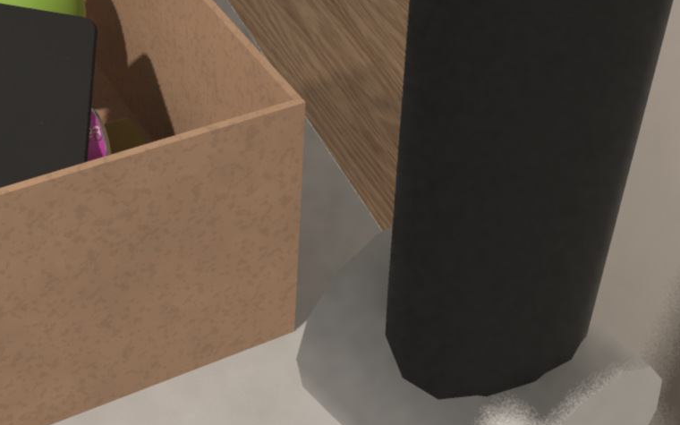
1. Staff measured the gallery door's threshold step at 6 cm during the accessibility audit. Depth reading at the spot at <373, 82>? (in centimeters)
About 195.4 centimetres.
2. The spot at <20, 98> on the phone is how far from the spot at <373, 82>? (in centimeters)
Somewhere around 135.6 centimetres.
